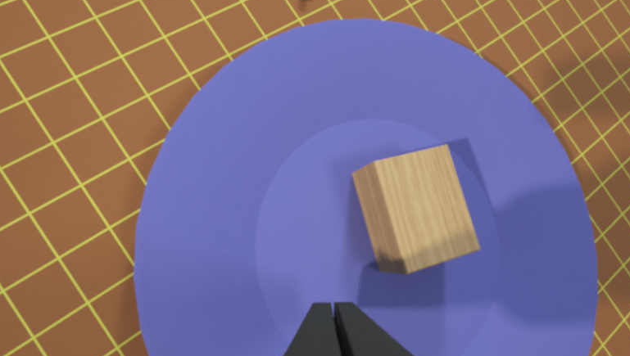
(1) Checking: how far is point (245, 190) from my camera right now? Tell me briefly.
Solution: Point (245, 190) sits about 7 inches away.
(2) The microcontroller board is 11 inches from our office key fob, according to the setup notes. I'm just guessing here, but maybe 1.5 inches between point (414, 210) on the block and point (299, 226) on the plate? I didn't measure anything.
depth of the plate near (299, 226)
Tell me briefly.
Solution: 7.3 inches.
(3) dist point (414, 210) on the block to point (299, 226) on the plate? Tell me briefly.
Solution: Looks like 2.1 inches.
